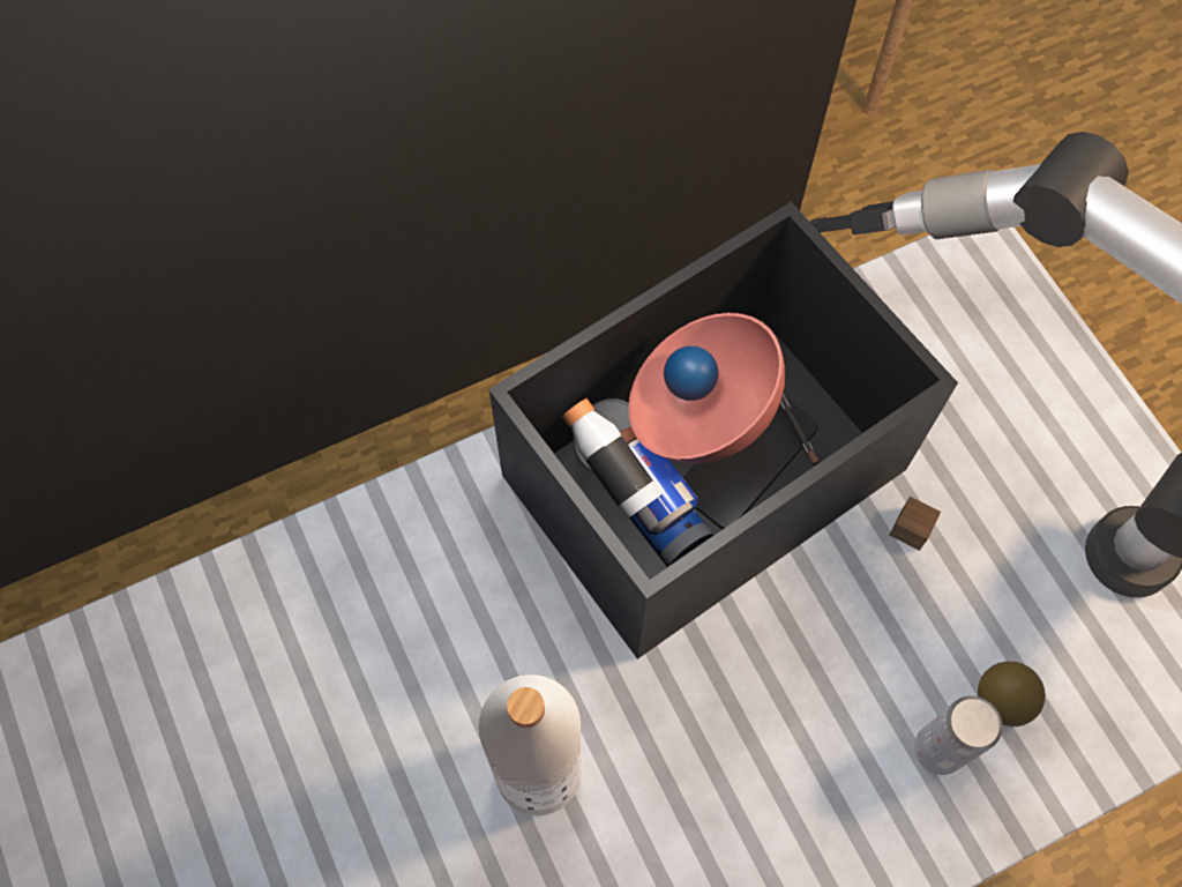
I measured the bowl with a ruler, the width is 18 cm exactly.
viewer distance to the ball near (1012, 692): 135.8 cm.
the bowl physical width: 18 cm.
